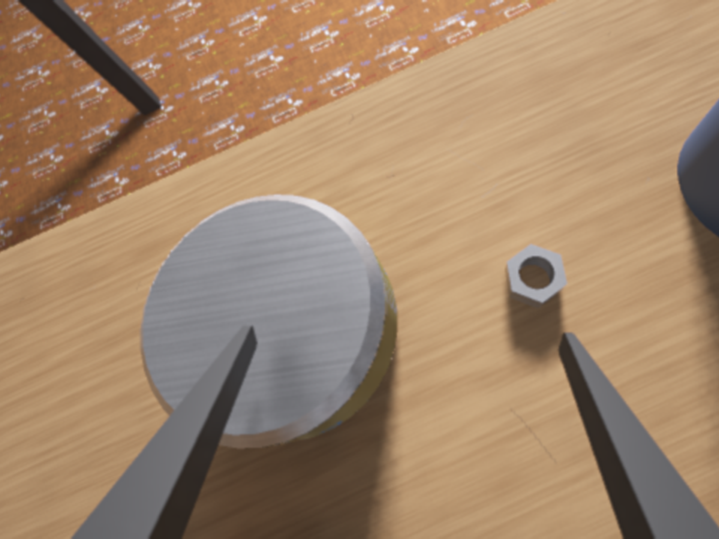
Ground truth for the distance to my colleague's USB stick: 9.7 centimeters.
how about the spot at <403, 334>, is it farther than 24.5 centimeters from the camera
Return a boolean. False
